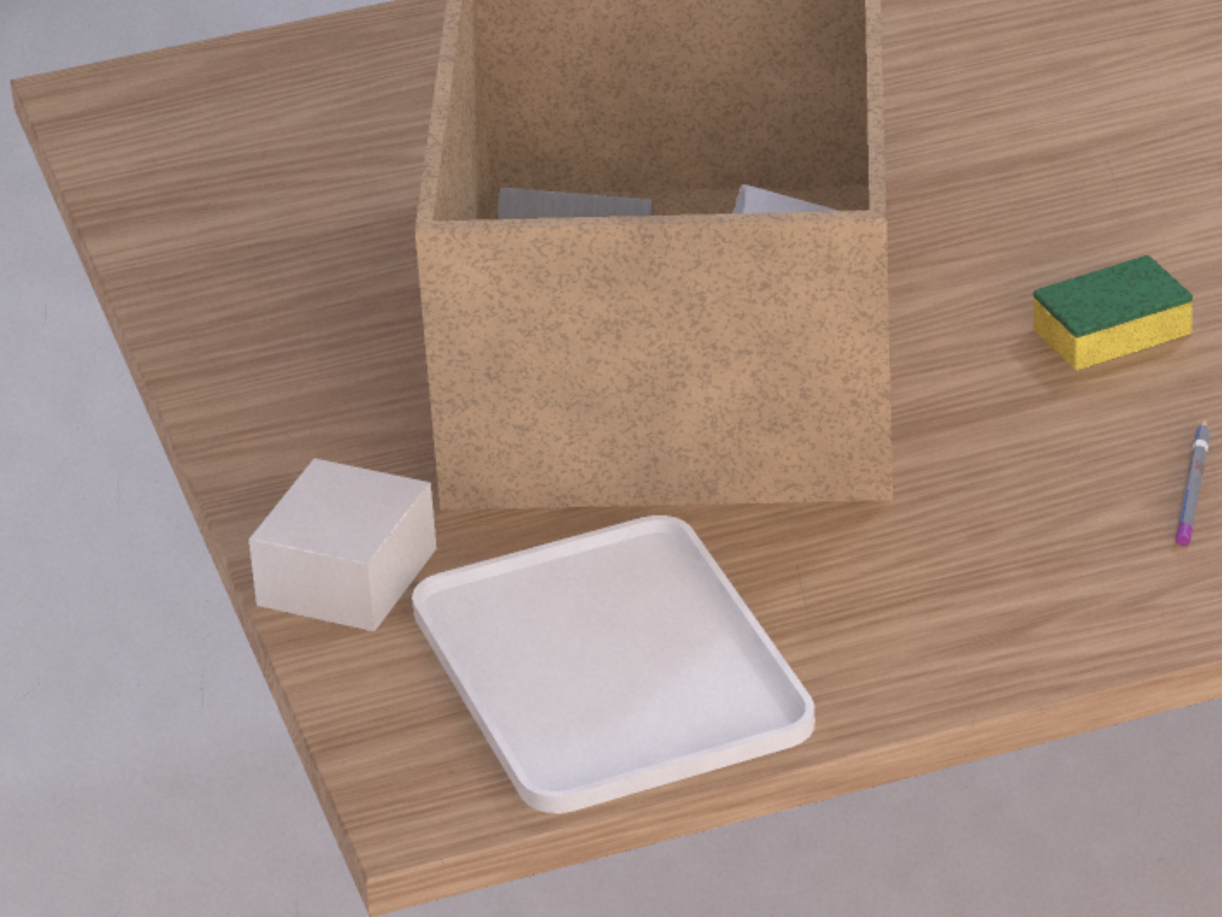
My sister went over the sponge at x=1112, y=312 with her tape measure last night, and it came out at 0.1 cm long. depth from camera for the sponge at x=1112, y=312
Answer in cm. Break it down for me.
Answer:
0.1 cm can't be right, so I'll go by the picture.
Physical size ≈ 10.4 cm
Endpoints: (1040, 334), (1184, 289)
Size in pixels = √((1184 − 1040)² + (334 − 289)²) = 151 px
Focal length ≈ 4490 px
Depth = focal length × physical size ÷ size in pixels = 4490 × 10.4 ÷ 151 = 309.2 cm
